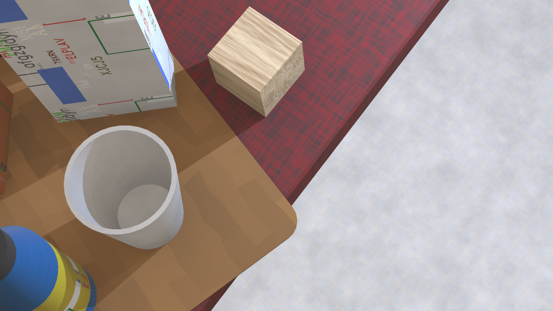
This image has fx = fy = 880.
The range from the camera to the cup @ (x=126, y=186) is 22.4 inches.
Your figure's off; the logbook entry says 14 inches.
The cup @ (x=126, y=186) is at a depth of 14 inches.
